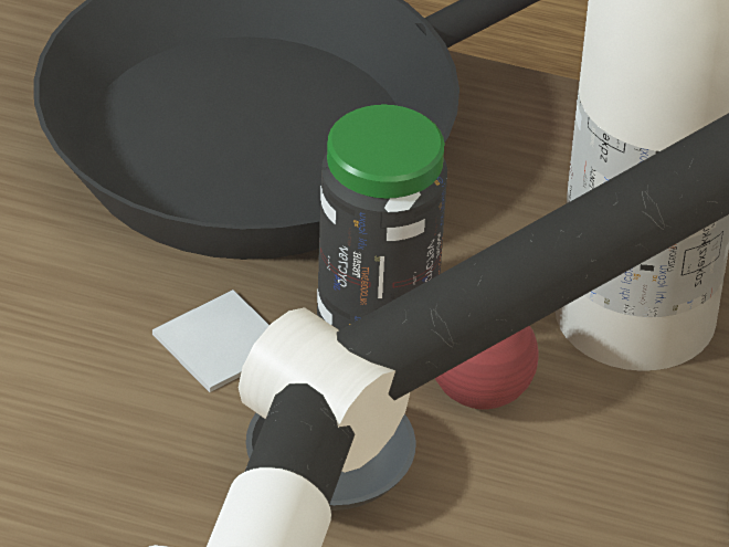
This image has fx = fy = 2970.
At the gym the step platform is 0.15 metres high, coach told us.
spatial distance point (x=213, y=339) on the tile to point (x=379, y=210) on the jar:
0.14 metres
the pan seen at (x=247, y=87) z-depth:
1.74 metres
